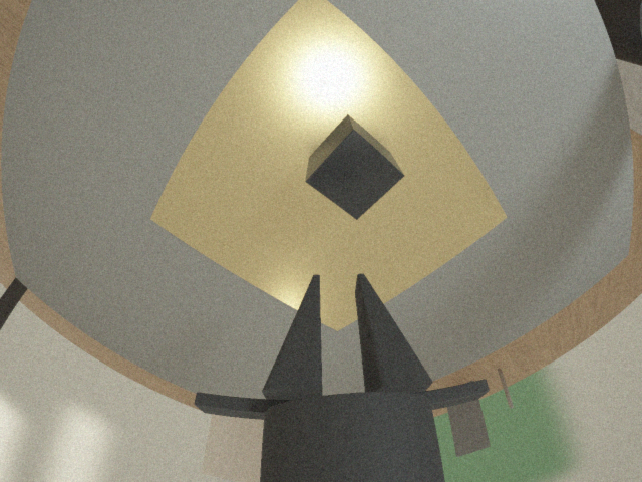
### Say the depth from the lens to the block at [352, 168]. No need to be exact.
Around 16 cm.

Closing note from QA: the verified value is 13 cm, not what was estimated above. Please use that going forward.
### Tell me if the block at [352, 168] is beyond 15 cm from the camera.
No.

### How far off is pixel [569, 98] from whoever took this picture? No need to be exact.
Around 12 cm.

